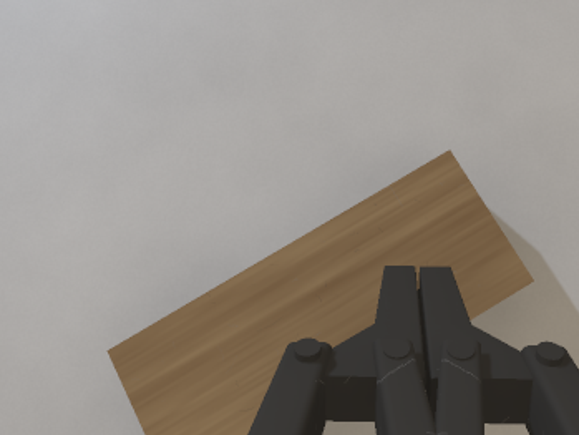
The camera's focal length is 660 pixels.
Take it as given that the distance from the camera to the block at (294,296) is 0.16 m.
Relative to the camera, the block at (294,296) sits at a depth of 0.16 m.
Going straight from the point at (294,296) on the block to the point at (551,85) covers 0.094 m.
